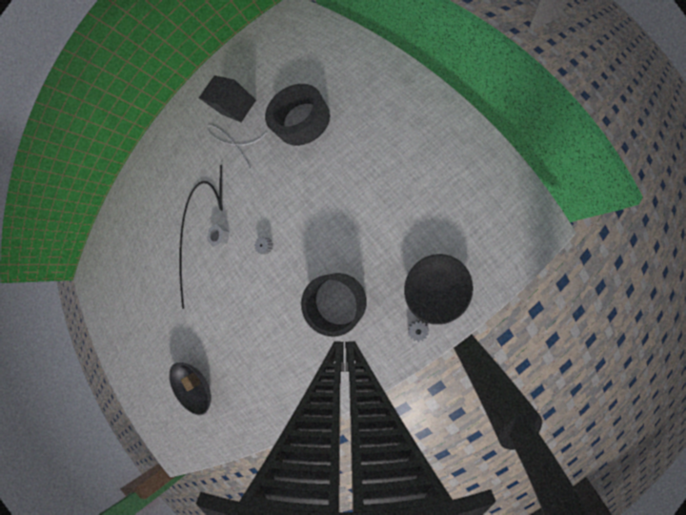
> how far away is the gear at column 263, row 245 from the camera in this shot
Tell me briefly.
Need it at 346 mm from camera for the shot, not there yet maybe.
About 428 mm.
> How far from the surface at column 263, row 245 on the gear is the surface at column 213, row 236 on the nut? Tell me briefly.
~125 mm
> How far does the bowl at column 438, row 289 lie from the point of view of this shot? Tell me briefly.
374 mm from the camera.
